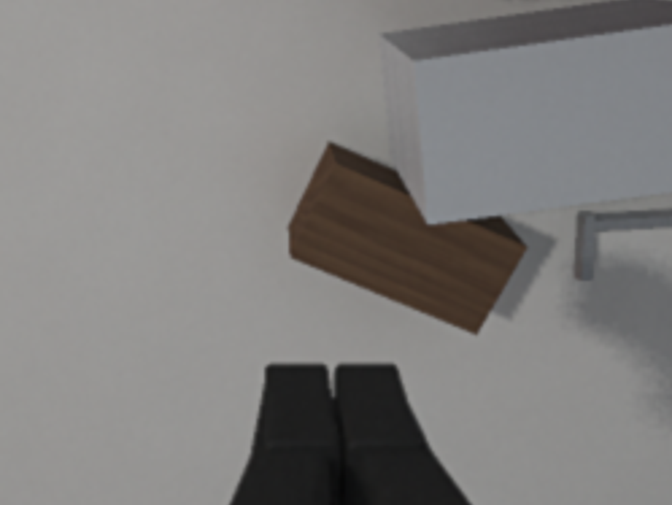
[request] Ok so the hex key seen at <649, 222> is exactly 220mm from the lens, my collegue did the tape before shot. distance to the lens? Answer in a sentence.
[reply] The range from the camera to the hex key seen at <649, 222> is 220mm.
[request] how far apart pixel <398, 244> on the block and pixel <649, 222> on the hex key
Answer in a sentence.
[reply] A straight line from pixel <398, 244> on the block to pixel <649, 222> on the hex key would be 75mm long.
